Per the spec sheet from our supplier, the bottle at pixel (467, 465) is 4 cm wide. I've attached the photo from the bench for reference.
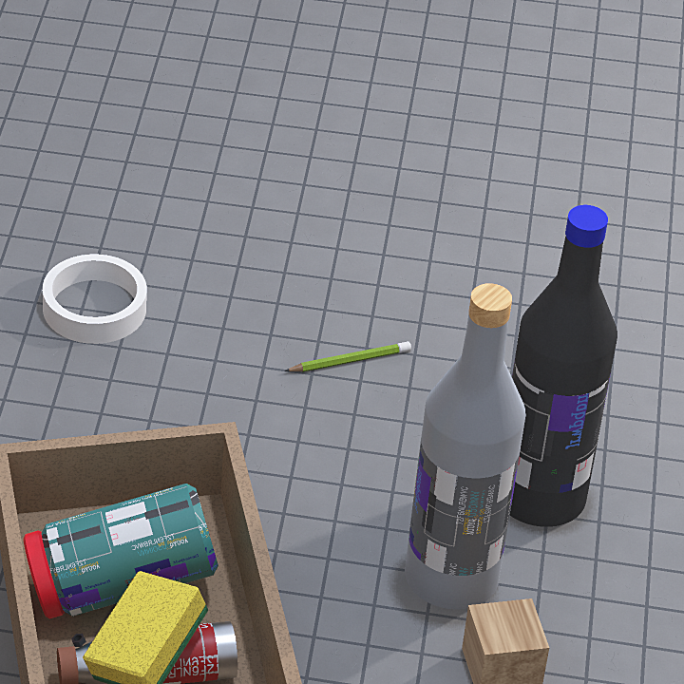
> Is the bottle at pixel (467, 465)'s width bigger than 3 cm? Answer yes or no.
yes
